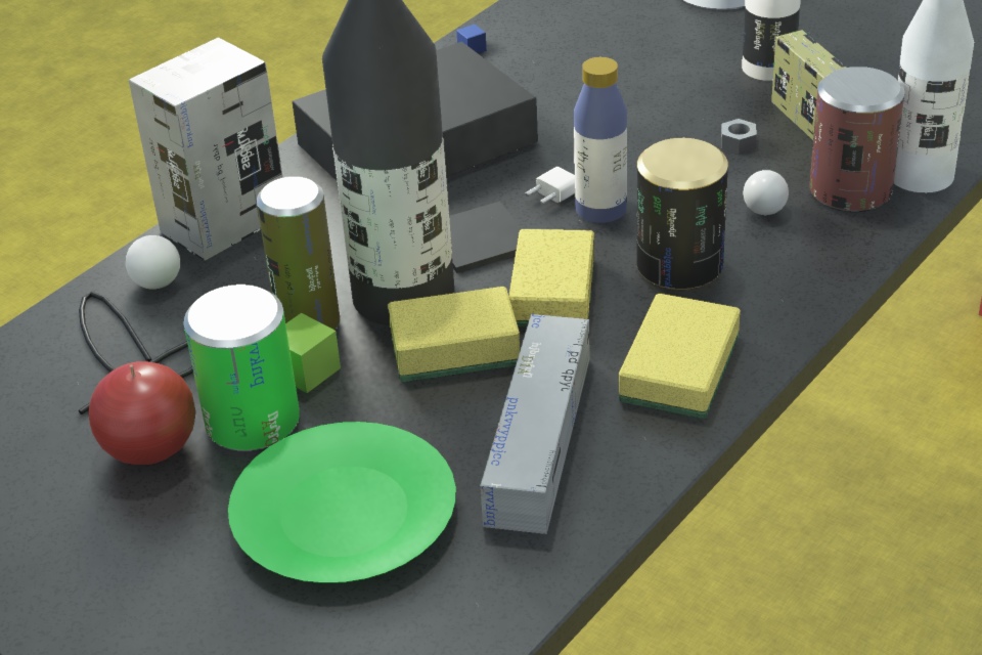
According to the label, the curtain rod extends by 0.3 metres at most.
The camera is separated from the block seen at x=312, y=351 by 1.32 metres.
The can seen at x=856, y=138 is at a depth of 1.44 metres.
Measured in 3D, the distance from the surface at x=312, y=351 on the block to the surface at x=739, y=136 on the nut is 0.49 metres.
